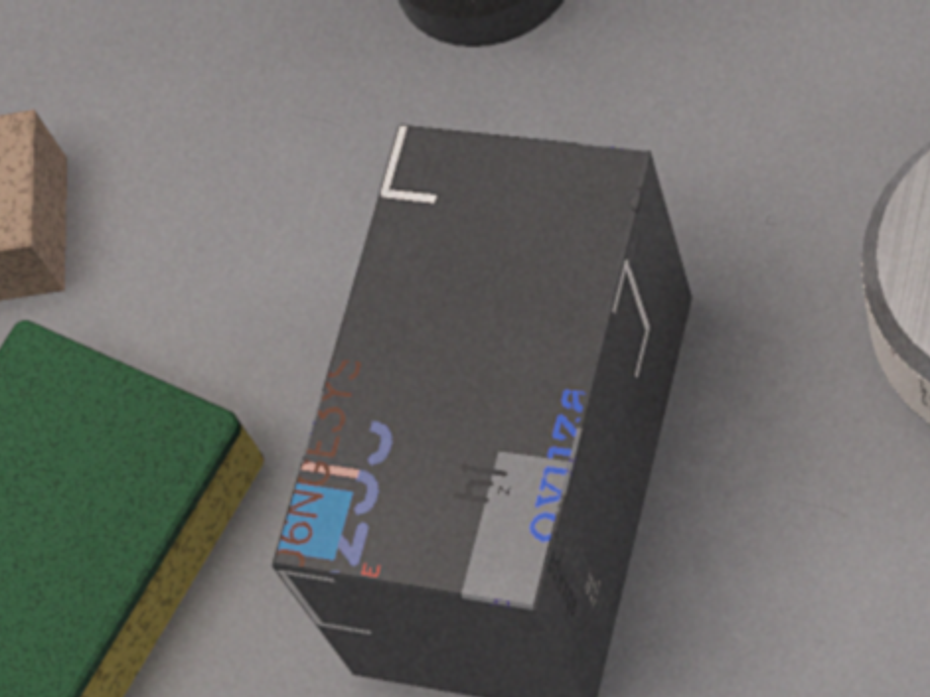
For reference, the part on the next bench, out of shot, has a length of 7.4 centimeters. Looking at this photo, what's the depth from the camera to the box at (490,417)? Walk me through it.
Real size ≈ 14.0 cm
Edges: (421, 686), (551, 141)
Size in pixels = √((551 - 421)² + (686 - 141)²) = 560 px
Focal length ≈ 2580 px
Depth = focal length · real size / size in pixels = 2580 · 14.0 / 560 = 64.5 cm
